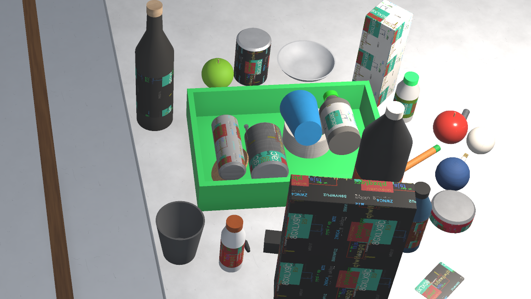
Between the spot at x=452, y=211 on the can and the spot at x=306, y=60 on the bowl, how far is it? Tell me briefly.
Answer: Estimated: 51 cm.
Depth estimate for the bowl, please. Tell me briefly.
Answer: About 213 cm from the camera.
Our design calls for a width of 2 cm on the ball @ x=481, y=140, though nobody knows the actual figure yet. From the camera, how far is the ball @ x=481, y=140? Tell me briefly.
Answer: About 192 cm.
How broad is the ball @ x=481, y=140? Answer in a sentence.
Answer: I'd say 5 cm.
